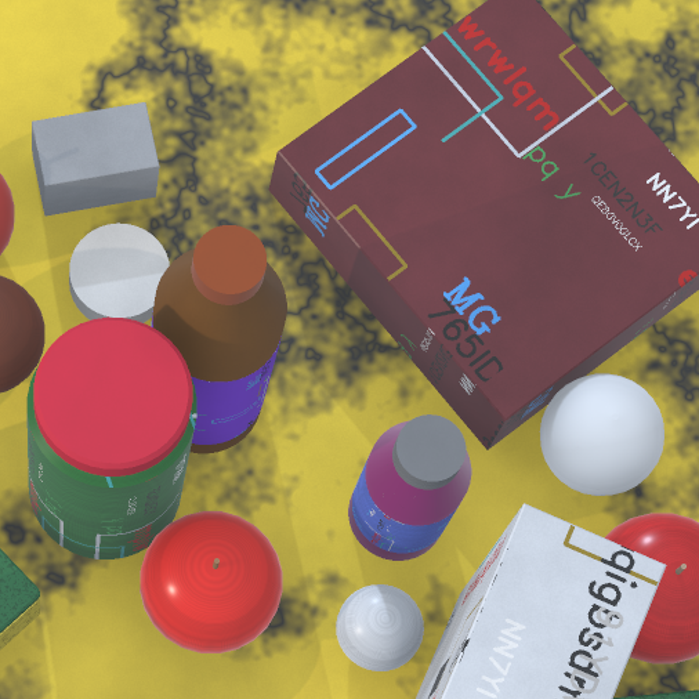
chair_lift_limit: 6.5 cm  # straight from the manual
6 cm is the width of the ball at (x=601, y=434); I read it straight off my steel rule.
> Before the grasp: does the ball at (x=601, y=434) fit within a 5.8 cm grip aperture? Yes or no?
No.
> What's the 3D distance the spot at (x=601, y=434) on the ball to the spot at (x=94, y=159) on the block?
Straight line: 29.2 cm.
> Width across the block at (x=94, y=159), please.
6.2 cm wide.
